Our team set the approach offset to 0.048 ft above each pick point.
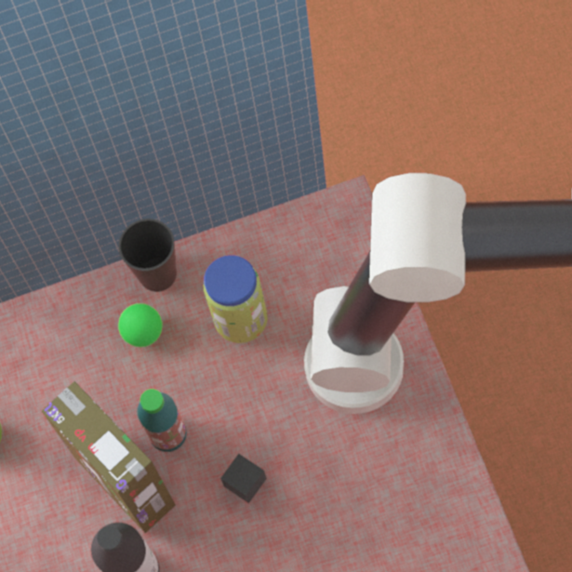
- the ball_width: 0.2 ft
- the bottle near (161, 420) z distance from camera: 6.8 ft
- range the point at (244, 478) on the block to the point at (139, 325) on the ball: 0.9 ft
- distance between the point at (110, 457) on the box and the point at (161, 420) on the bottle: 0.4 ft
